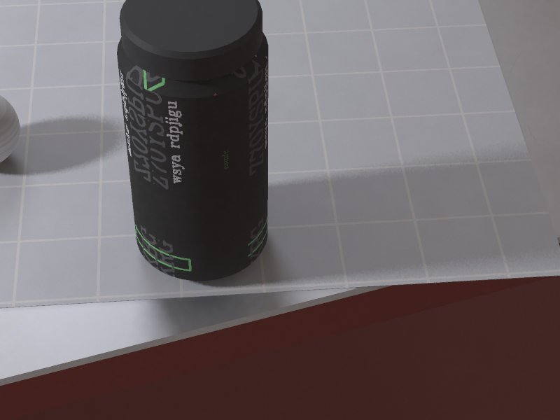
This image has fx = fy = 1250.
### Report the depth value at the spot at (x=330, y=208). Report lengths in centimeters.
It's about 63 cm away.

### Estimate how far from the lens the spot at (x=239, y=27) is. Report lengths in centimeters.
The depth is 51 cm.

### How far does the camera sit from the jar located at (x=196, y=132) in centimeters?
About 52 cm from the camera.

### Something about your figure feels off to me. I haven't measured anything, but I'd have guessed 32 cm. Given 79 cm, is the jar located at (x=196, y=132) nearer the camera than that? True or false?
true

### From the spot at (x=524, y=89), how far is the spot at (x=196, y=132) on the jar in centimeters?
25 cm

